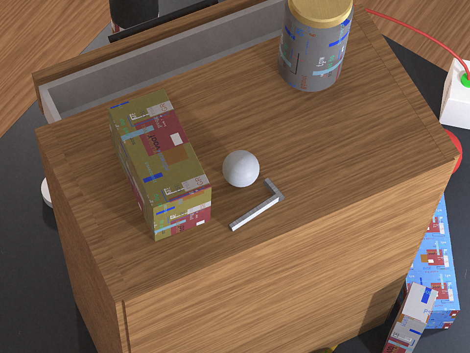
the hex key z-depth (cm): 118.4
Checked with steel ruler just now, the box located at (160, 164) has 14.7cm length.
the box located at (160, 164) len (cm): 14.7
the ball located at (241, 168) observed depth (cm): 117.4
